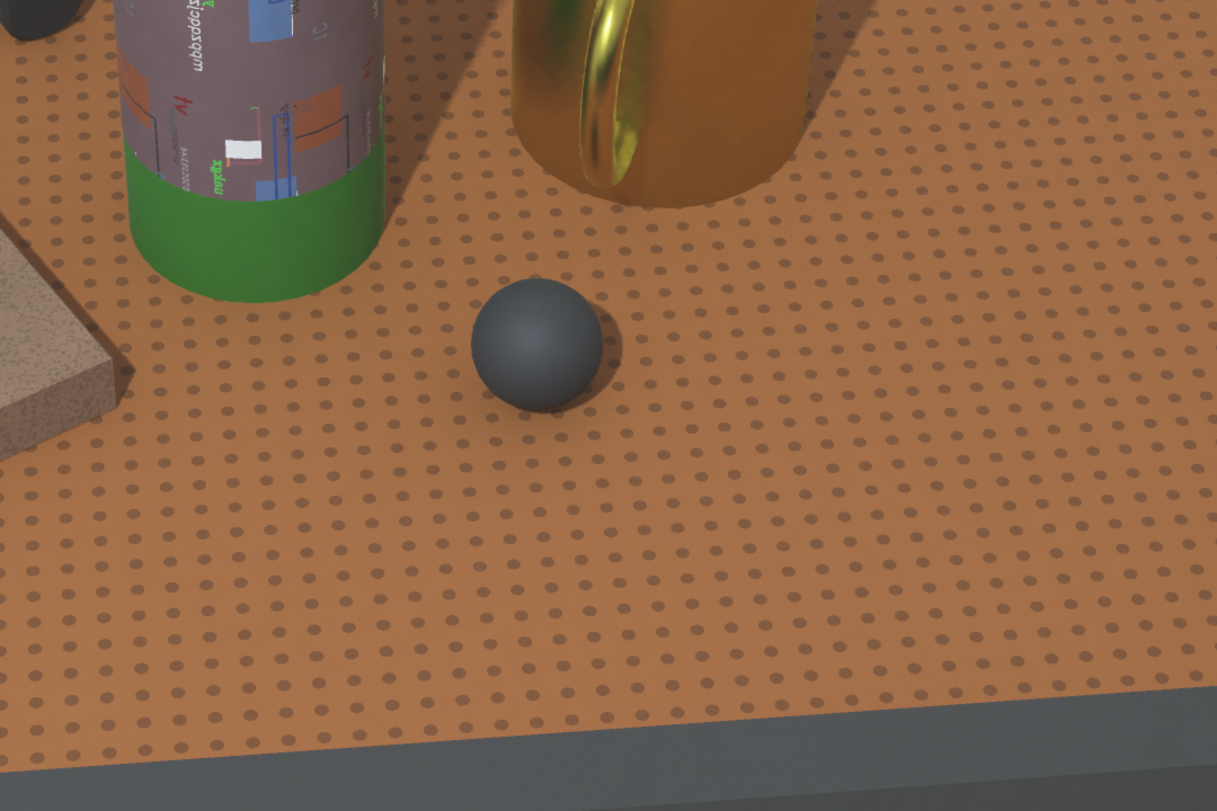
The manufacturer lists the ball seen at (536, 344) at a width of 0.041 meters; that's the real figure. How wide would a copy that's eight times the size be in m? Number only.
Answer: 0.328
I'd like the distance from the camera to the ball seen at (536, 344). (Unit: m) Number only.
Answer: 1.135
